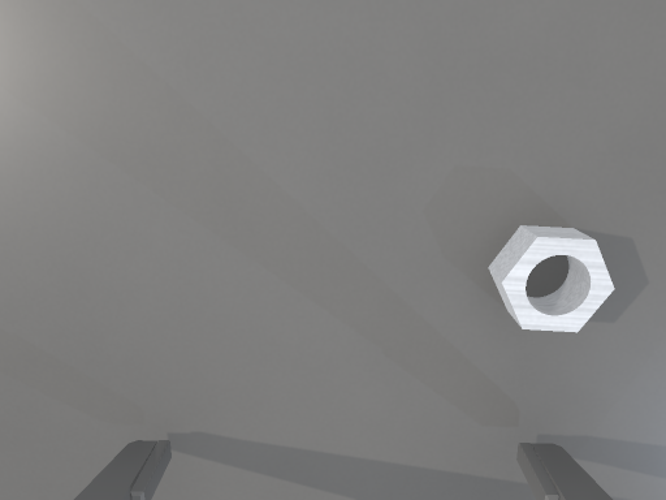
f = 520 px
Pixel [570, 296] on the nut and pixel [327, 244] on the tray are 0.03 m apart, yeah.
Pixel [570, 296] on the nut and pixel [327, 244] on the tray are 0.03 m apart.
